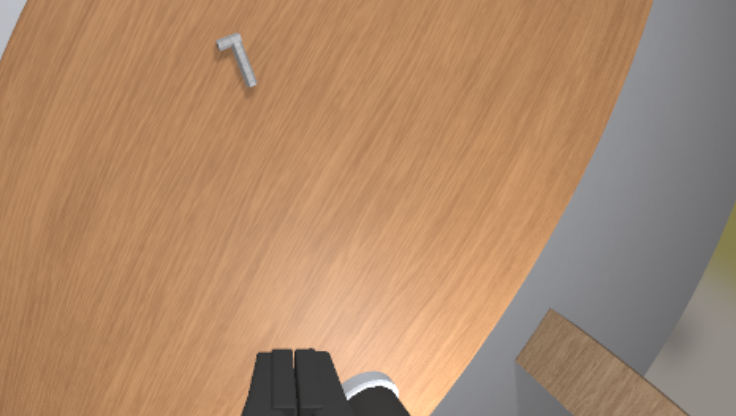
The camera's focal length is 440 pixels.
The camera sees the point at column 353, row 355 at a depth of 480 mm.
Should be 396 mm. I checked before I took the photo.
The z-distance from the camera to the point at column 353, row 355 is 396 mm.
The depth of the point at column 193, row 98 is 266 mm.
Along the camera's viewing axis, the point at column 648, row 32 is 1655 mm out.
